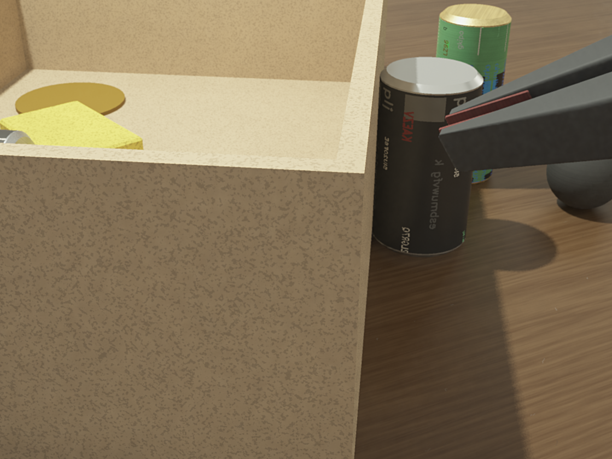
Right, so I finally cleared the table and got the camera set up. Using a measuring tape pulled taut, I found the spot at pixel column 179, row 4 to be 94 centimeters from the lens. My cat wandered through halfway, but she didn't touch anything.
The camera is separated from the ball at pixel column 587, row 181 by 65.4 centimeters.
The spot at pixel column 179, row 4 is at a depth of 94 centimeters.
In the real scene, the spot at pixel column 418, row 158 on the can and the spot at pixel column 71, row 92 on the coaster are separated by 48.6 centimeters, point to point.
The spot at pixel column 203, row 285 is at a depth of 33.8 centimeters.
